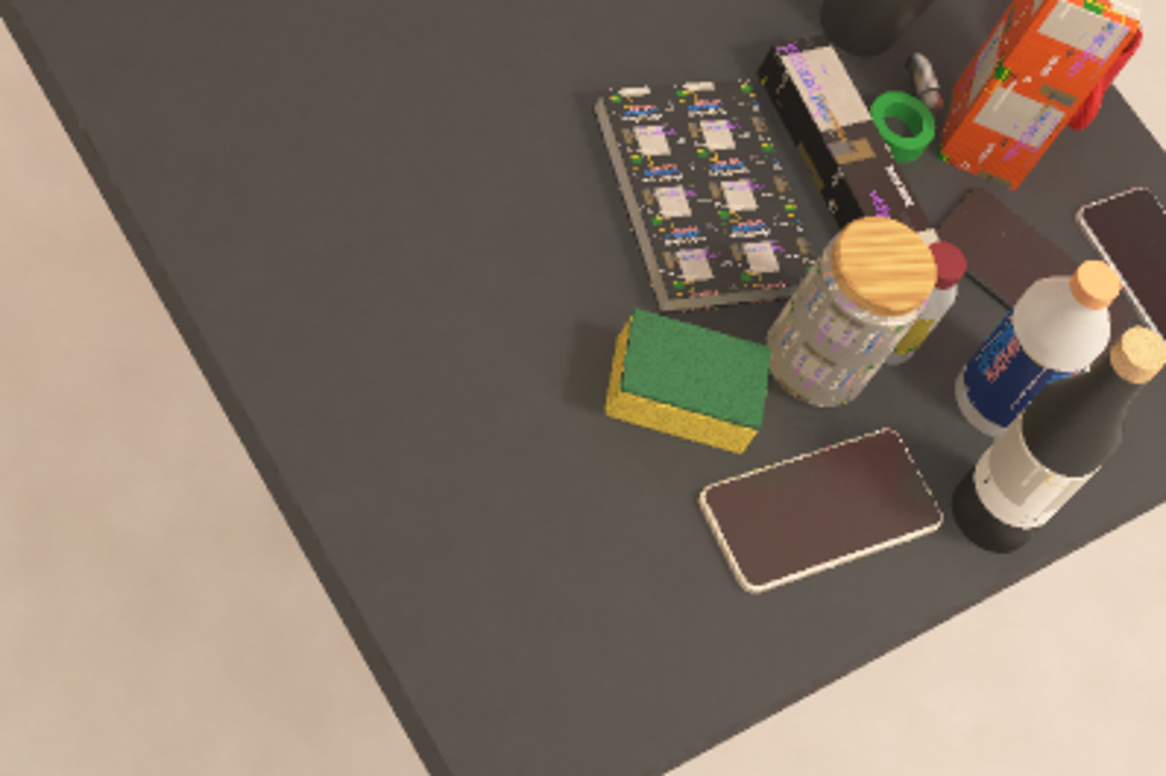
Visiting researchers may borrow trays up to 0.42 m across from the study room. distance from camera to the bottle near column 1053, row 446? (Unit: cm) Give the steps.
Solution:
Real size ~ 5.7 cm
Opposite edges: (1029, 407), (1097, 468)
Size in the image = sqrt((1097 - 1029)**2 + (468 - 407)**2) = 91 px
Focal length ~ 2520 px
Depth = focal length * real size / size in the image = 2520 * 5.7 / 91 = 157.8 cm
